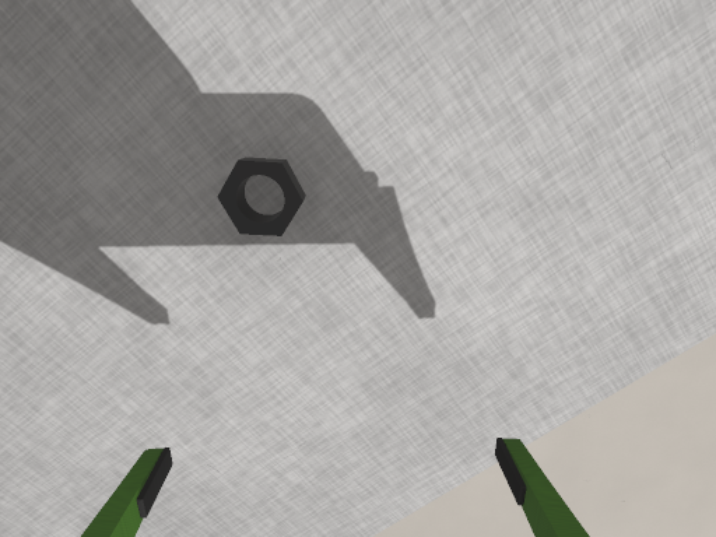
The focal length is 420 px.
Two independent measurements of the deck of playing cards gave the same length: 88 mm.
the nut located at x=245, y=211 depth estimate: 151 mm
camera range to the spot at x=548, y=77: 150 mm
